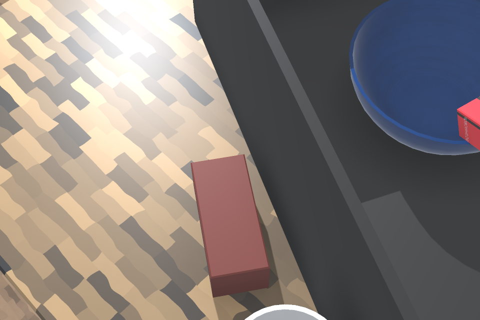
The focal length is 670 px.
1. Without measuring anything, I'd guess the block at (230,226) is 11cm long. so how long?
Approx. 10cm.
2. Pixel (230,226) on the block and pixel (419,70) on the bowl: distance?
Approx. 24cm.
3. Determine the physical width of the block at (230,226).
Approx. 4cm.
